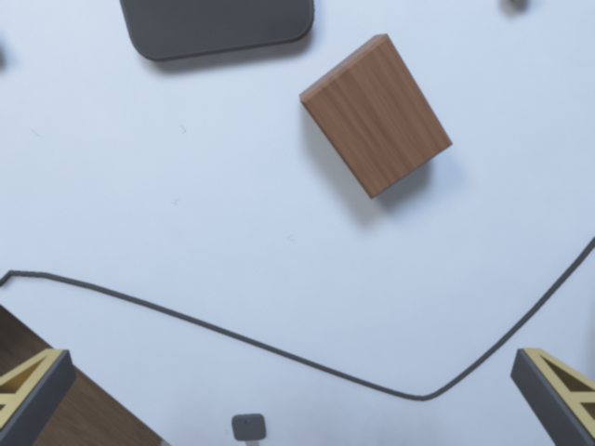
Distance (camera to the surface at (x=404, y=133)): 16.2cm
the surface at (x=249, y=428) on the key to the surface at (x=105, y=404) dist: 50.5cm
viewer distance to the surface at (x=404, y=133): 16.2cm
